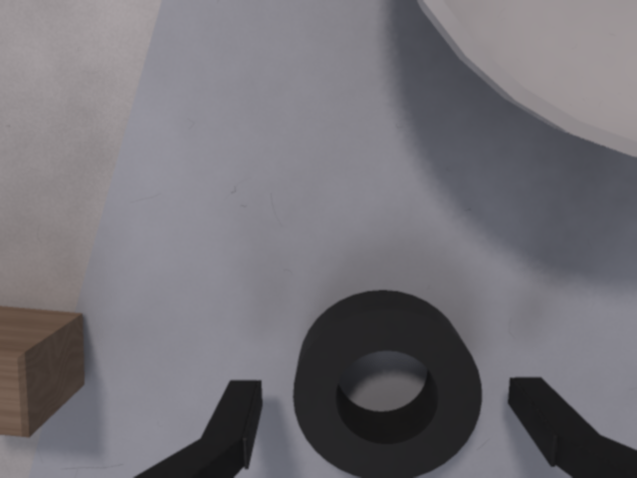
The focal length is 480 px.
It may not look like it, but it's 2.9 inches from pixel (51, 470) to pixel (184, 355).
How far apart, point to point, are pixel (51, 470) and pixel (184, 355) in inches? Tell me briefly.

Straight-line distance, pixel (51, 470) to pixel (184, 355): 2.9 inches.

